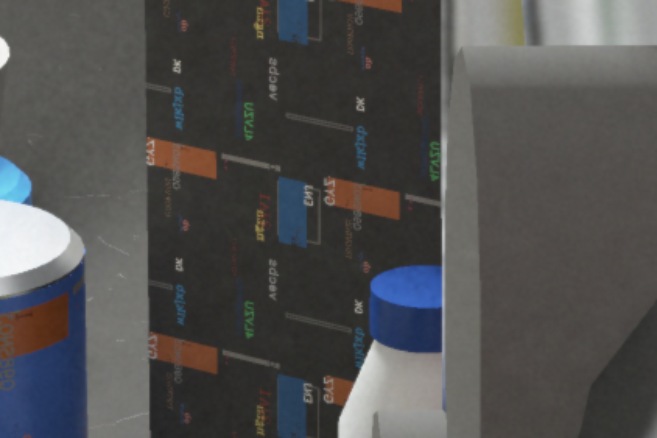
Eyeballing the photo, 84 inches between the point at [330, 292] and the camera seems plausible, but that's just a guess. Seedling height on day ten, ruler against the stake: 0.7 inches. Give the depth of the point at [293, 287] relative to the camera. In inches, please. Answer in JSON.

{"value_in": 45}

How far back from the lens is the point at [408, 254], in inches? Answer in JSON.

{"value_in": 44}

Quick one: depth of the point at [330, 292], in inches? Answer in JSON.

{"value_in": 44}

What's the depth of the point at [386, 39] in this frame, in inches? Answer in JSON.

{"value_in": 43}

